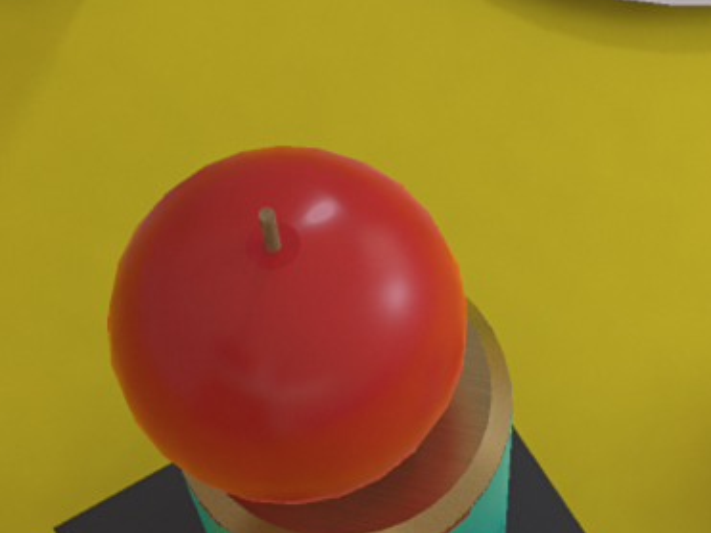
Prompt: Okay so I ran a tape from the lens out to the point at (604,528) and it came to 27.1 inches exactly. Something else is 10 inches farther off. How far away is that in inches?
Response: That would be 37.1 inches.

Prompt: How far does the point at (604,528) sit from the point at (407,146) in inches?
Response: Straight line: 7.9 inches.

